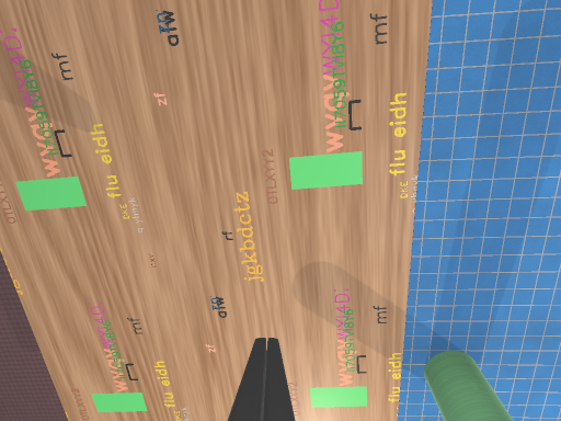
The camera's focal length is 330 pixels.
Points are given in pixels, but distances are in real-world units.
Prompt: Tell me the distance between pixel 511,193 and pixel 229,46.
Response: 17.9 cm

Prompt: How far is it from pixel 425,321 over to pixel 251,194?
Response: 14.4 cm

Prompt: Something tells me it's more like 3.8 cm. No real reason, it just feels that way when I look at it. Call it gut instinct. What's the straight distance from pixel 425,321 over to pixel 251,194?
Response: 14.4 cm

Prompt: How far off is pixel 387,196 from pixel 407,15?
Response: 9.5 cm

